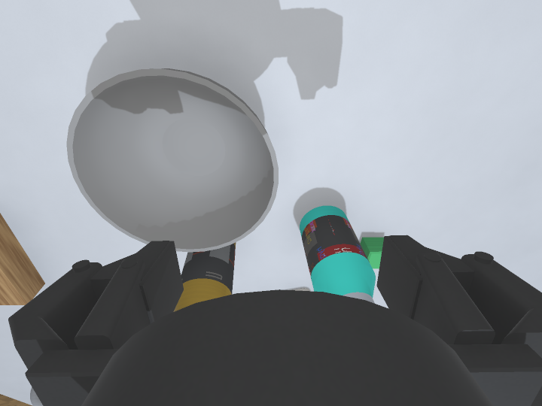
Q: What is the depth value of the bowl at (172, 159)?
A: 20.4 centimeters
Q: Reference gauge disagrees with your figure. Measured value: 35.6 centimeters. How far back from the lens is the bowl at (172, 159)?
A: 35.6 centimeters
